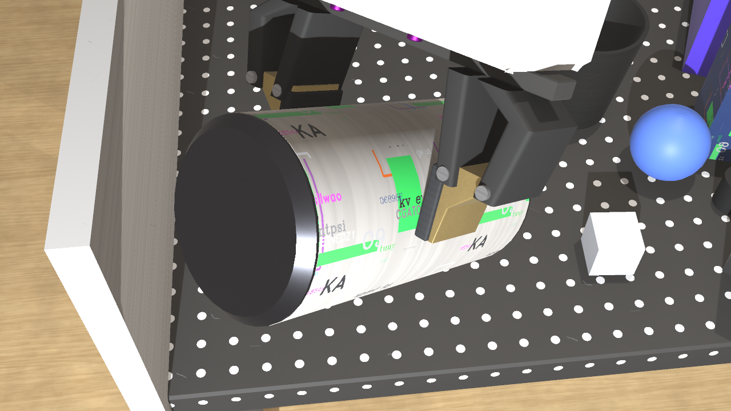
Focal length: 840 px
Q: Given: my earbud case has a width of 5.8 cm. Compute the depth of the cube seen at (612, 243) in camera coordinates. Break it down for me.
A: Actual span: about 4.3 cm
Opposite edges: (582, 244), (643, 242)
Span in the image = sqrt((643 - 582)^2 + (244 - 242)^2) = 61 px
Distance = focal length * actual span / span in the image = 840 * 4.3 / 61 = 59.2 cm
